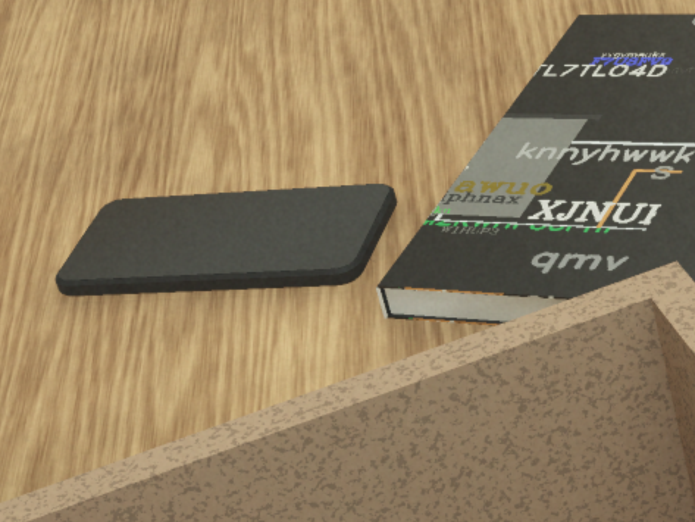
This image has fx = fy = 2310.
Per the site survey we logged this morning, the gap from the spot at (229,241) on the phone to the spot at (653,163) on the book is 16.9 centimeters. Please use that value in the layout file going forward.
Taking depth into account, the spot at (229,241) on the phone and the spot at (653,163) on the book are 16.9 centimeters apart.
